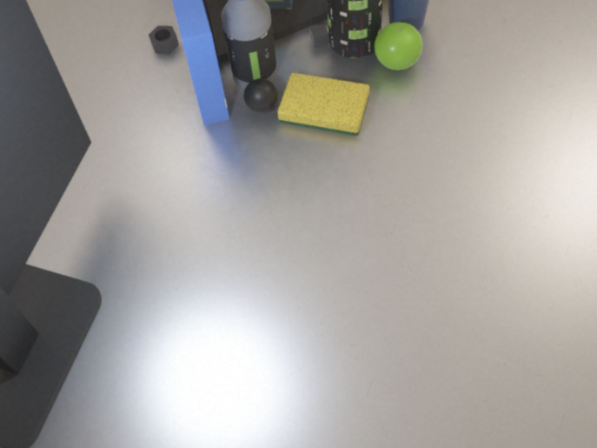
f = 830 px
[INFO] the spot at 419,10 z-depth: 118 centimeters
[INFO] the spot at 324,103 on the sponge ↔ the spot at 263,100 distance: 8 centimeters
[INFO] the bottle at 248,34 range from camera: 109 centimeters
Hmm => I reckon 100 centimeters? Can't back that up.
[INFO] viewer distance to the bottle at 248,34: 109 centimeters
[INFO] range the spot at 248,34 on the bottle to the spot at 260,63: 6 centimeters
